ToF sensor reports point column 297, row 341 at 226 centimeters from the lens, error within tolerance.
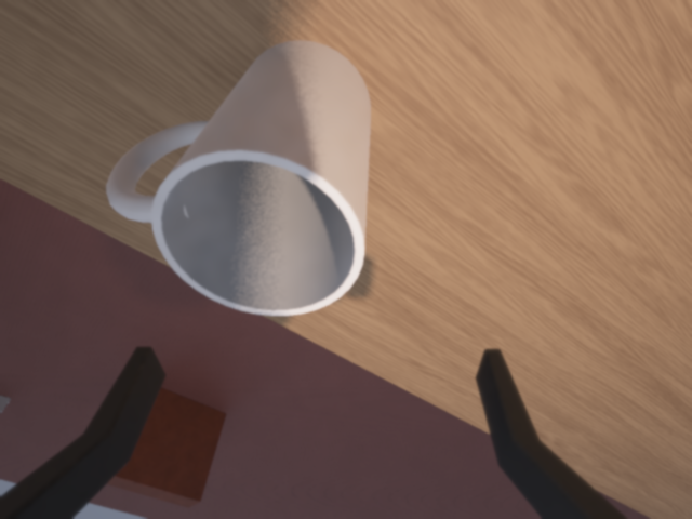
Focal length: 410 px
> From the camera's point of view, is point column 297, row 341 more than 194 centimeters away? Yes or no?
yes
